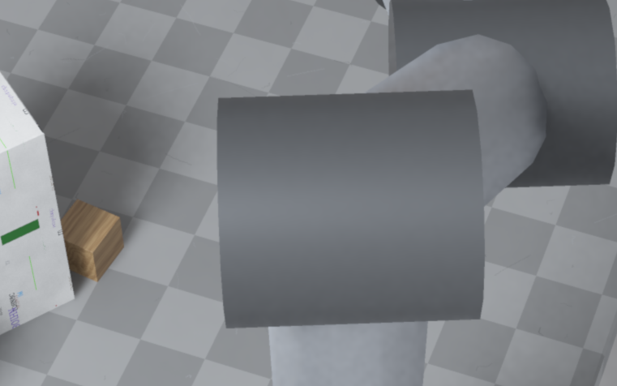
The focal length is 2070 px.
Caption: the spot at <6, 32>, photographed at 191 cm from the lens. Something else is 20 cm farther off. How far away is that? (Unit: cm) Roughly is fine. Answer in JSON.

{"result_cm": 211}

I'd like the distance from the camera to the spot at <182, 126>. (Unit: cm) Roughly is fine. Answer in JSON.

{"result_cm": 183}

